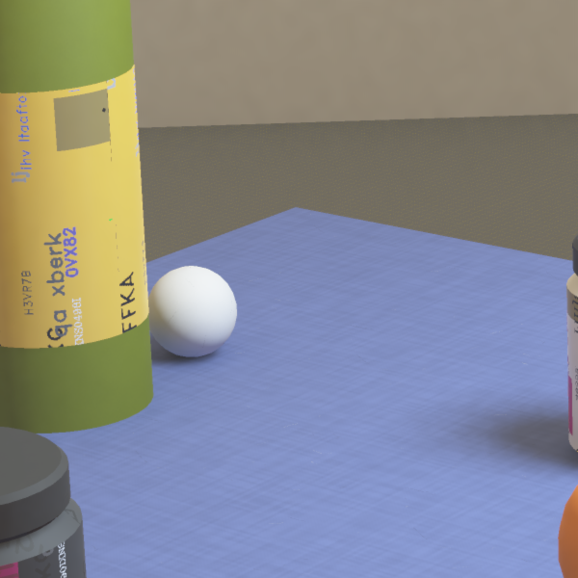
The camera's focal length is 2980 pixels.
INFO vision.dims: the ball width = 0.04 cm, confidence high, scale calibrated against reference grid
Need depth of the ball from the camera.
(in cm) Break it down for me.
0.04 cm can't be right, so I'll go by the picture.
Real size ≈ 4.1 cm
Edges: (149, 311), (236, 311)
Size in pixels = 236 - 149 = 87 px
Depth = focal length · real size / size in pixels = 2980 · 4.1 / 87 = 140.4 cm
